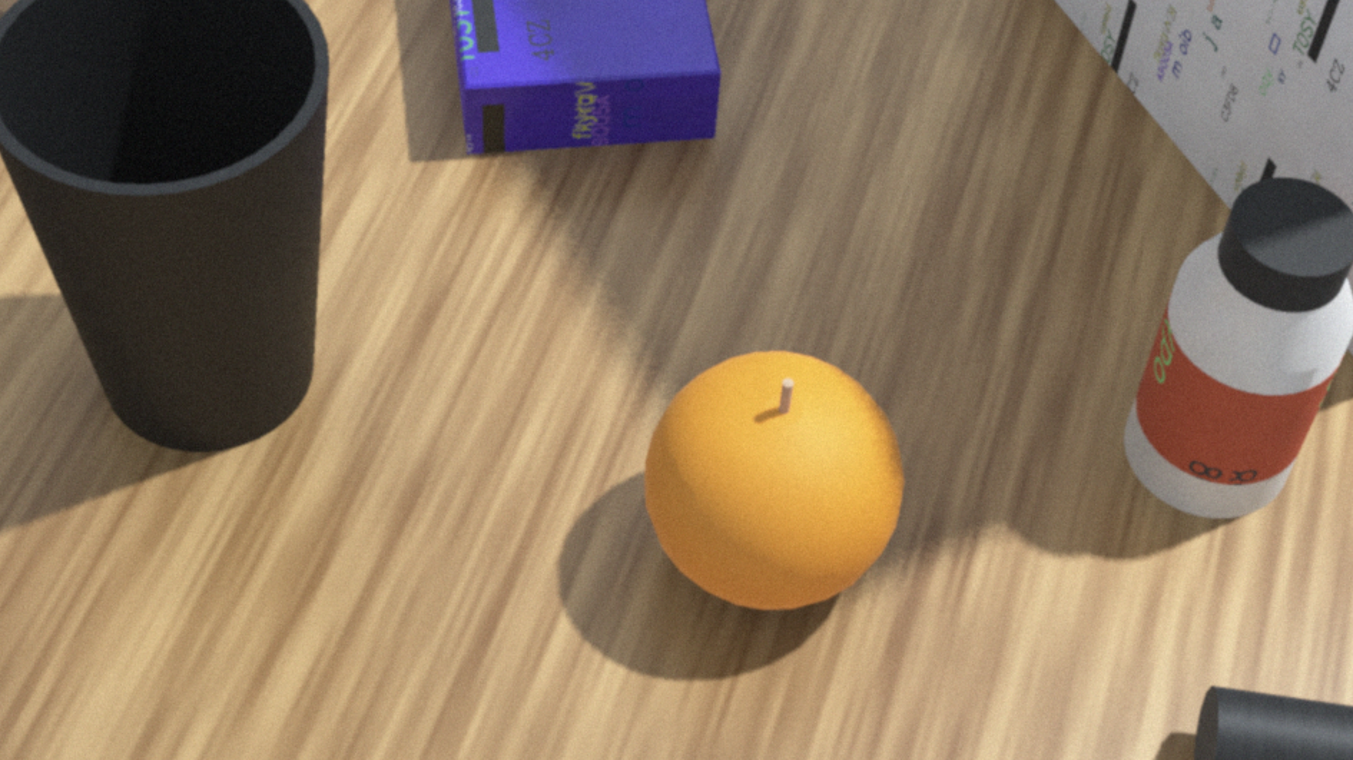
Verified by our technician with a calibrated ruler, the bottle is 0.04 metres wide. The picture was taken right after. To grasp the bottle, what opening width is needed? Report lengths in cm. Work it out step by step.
True size = 4.0 cm (as stated)
There's nothing to calculate: the width is 4.0 cm.
